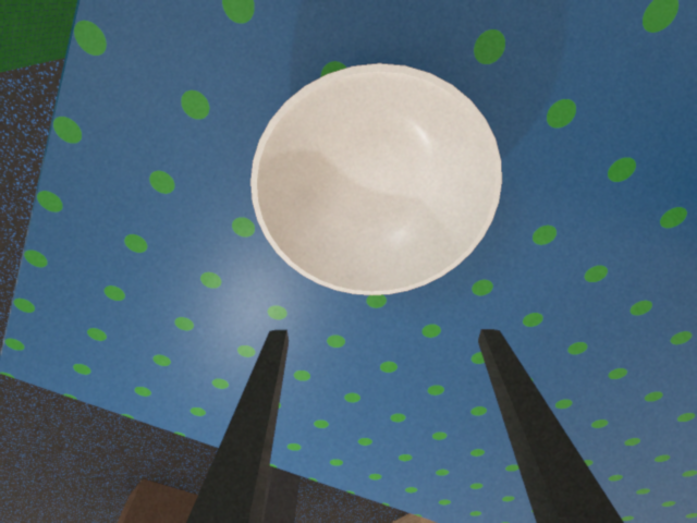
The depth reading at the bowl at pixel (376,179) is 0.236 meters.
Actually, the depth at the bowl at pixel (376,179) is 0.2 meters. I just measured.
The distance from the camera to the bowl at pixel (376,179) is 0.2 meters.
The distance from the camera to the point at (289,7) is 0.16 meters.
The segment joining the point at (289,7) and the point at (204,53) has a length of 0.044 meters.
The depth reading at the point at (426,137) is 0.185 meters.
